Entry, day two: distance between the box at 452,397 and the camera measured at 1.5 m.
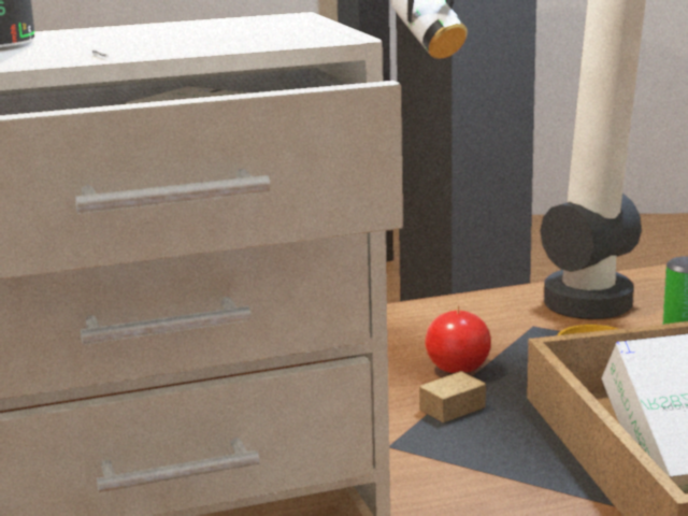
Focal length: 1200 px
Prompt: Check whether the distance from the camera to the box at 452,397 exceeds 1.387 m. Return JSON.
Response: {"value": true}

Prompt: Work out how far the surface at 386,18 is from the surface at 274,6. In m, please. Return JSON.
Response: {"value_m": 0.749}

